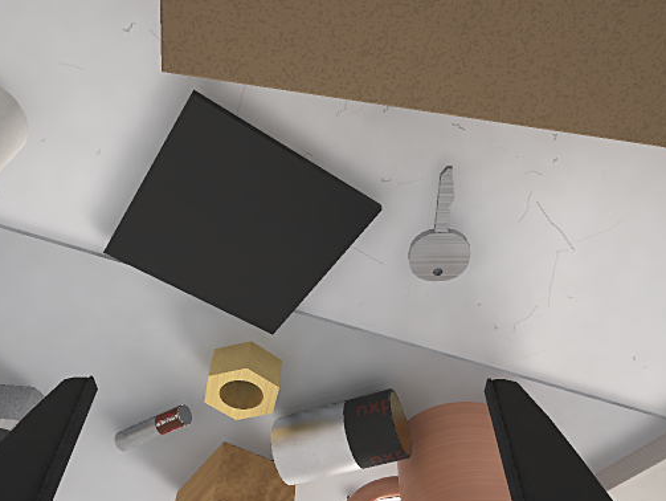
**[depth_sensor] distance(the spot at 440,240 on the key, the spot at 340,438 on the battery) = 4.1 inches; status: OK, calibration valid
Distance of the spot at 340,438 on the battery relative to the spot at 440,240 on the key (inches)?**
4.1 inches.

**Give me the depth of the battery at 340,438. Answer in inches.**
About 10.5 inches.

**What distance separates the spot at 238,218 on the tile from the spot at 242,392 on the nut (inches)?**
About 3.9 inches.

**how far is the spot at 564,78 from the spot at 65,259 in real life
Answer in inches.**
About 7.8 inches.

